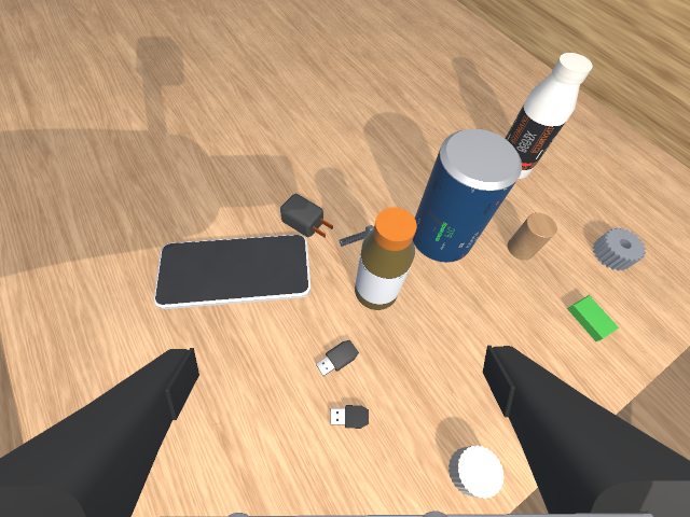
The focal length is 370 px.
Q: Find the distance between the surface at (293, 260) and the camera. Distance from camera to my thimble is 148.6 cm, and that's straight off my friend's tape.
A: 37 cm
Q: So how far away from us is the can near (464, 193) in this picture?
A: 29.3 cm
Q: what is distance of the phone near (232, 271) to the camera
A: 36 cm
